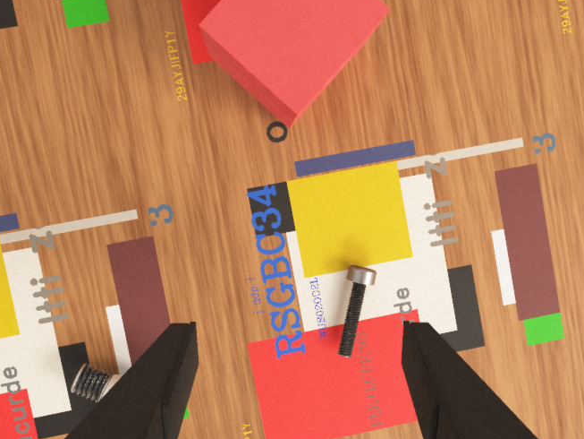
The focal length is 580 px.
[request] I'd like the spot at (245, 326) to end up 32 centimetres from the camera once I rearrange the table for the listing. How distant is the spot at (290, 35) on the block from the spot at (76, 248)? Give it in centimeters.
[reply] 11.9
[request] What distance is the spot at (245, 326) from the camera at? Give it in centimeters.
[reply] 23.8
